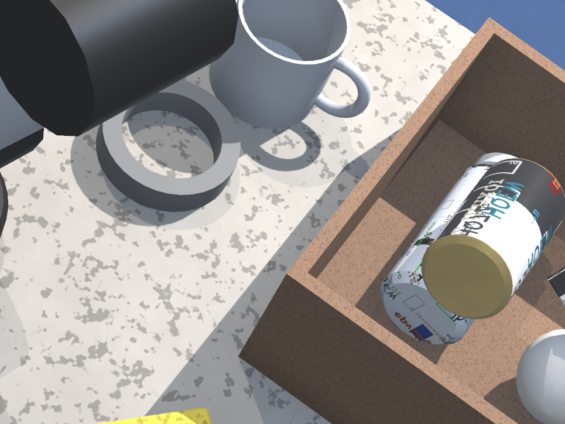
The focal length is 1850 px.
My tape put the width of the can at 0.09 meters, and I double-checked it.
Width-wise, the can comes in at 0.09 meters.
